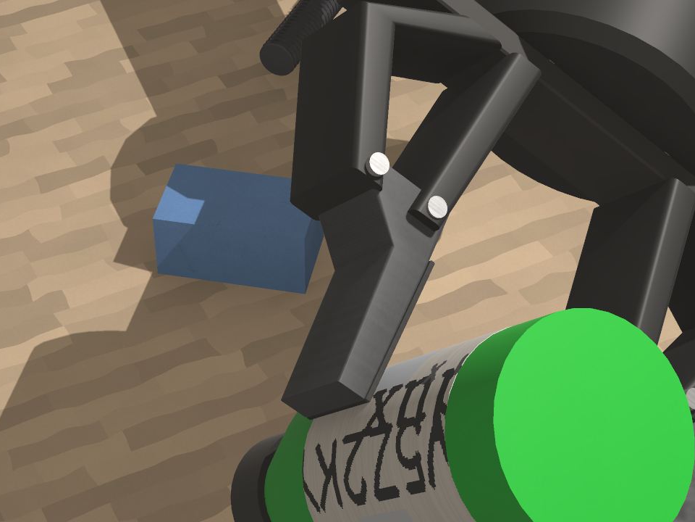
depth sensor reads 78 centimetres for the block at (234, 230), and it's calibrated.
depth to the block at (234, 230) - 78 centimetres
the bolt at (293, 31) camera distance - 90 centimetres
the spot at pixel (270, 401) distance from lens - 75 centimetres
